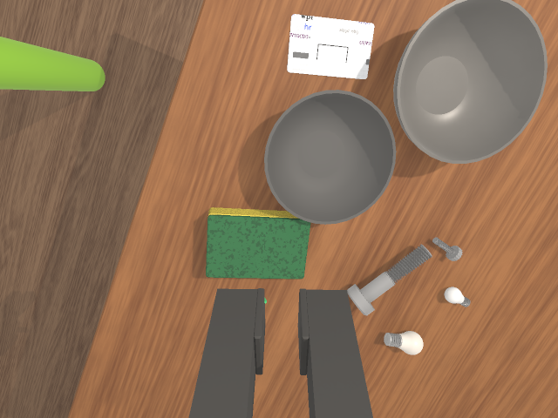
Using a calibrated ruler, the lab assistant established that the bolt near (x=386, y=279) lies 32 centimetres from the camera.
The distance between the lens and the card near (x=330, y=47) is 27 centimetres.
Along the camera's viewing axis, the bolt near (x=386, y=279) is 32 centimetres out.
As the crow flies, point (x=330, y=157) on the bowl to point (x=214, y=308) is 23 centimetres.
